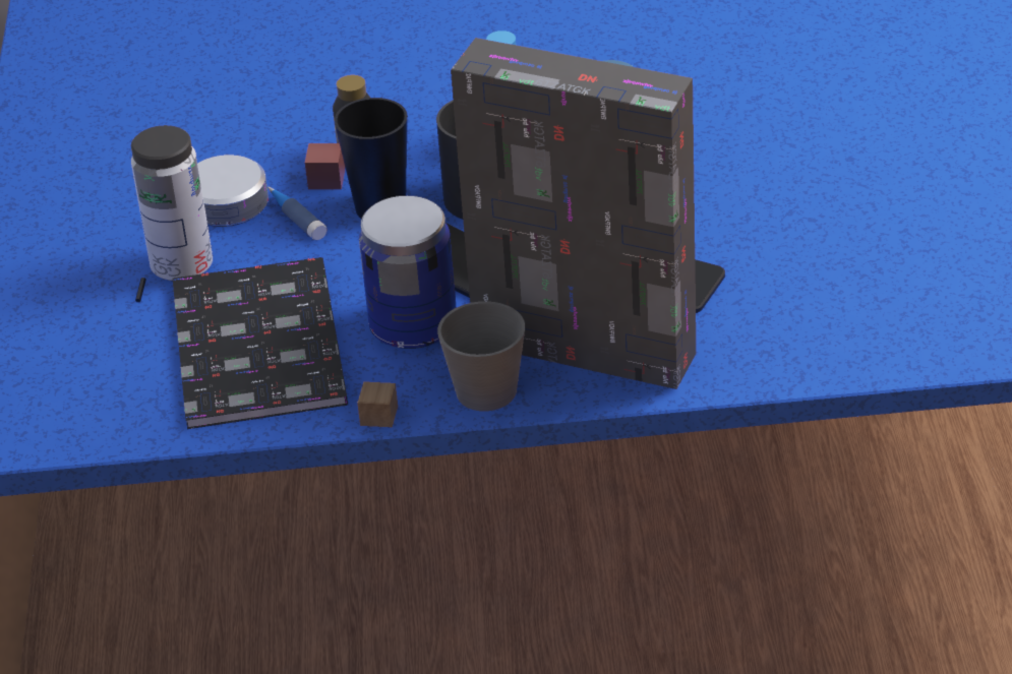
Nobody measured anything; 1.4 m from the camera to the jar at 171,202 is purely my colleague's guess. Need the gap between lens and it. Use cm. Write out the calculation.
Actual size ~ 15.4 cm
Edge pixels: (157, 126), (185, 276)
Apparent size = sqrt((185 - 157)**2 + (276 - 126)**2) = 153 px
Focal length ~ 2490 px
Depth = focal length * actual size / apparent size = 2490 * 15.4 / 153 = 250.6 cm
